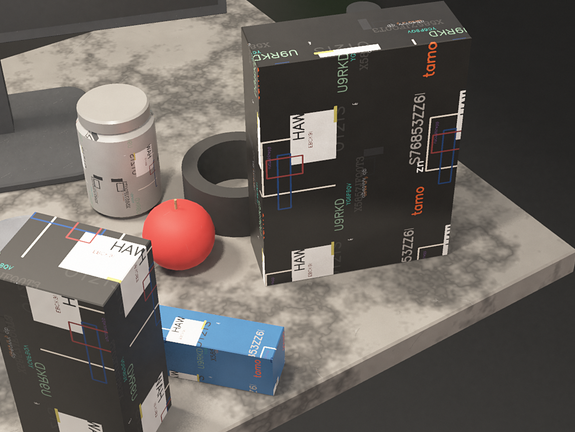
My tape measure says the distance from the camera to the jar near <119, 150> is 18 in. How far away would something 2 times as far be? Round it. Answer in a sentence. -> It works out to 36 in.
